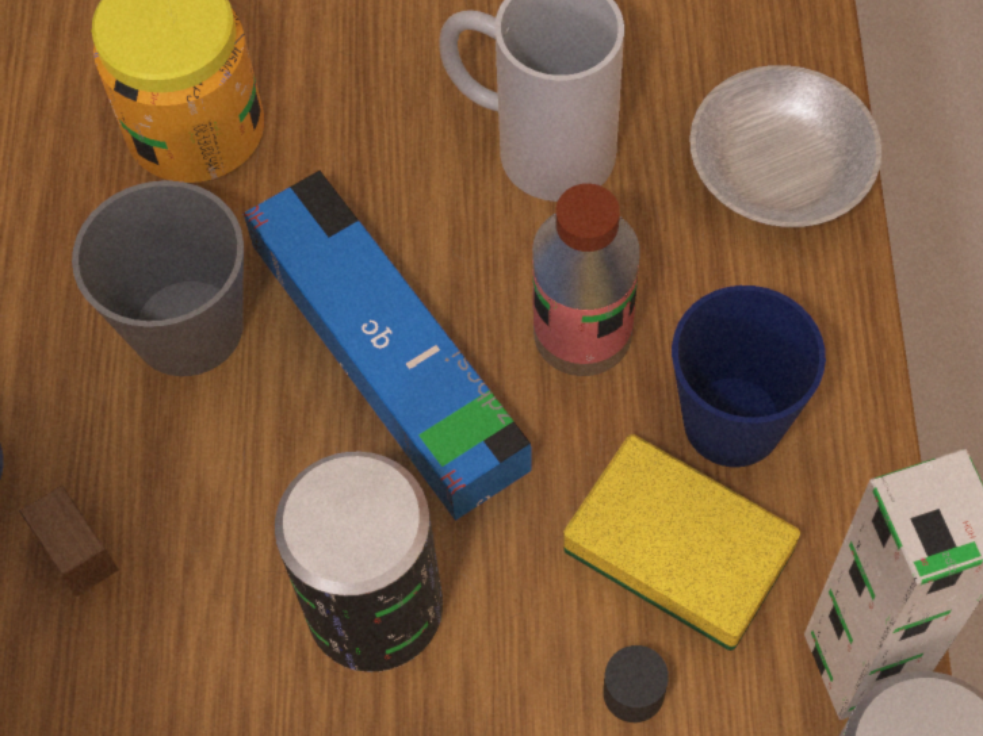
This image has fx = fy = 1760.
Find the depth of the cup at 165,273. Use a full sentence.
The depth of the cup at 165,273 is 92.6 centimetres.

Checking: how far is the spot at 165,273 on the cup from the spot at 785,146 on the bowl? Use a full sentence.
The segment joining the spot at 165,273 on the cup and the spot at 785,146 on the bowl has a length of 34.6 centimetres.

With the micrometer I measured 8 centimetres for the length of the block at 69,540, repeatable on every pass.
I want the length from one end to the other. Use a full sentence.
The span of the block at 69,540 along its longest direction is 8 centimetres.

